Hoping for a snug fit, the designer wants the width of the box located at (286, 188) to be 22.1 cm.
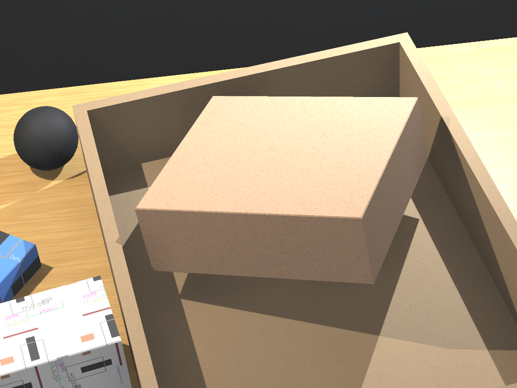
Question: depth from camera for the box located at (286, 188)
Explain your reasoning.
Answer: Physical span: about 21.0 cm
Opposite edges: (148, 189), (413, 190)
Span in the image = sqrt((413 - 148)^2 + (190 - 189)^2) = 265 px
Focal length: about 1330 px
Depth = focal length * physical span / span in the image = 1330 * 21.0 / 265 = 105.4 cm
